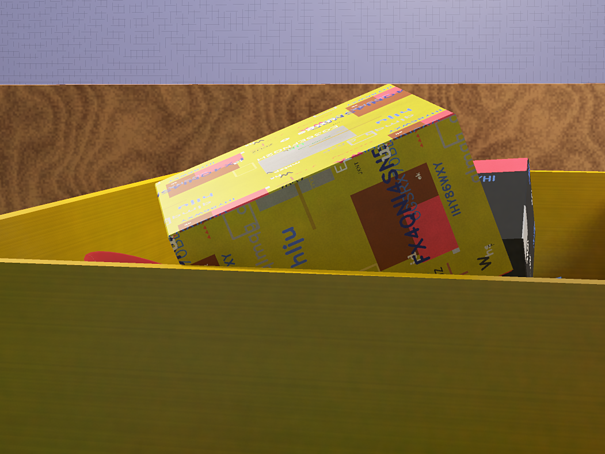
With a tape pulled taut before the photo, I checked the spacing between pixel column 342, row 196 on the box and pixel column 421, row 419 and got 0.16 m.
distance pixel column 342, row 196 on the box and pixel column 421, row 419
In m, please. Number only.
0.16
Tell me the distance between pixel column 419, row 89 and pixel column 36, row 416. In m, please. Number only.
0.953
